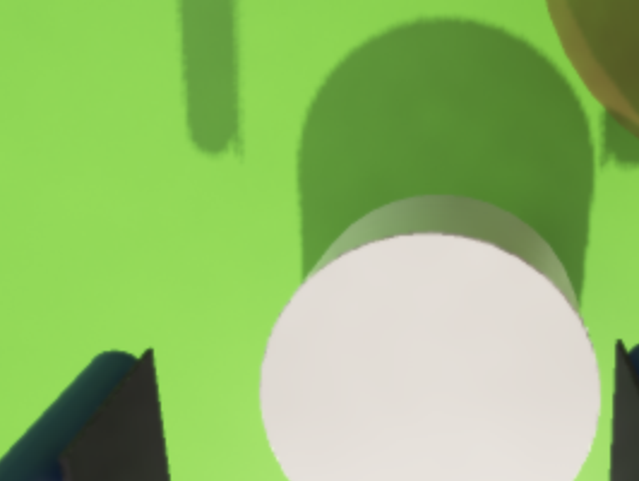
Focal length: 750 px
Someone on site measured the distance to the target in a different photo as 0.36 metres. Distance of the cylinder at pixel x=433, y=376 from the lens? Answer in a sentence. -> The cylinder at pixel x=433, y=376 is at a depth of 0.112 metres.
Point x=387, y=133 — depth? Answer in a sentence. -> Point x=387, y=133 has a depth from the camera of 0.132 metres.
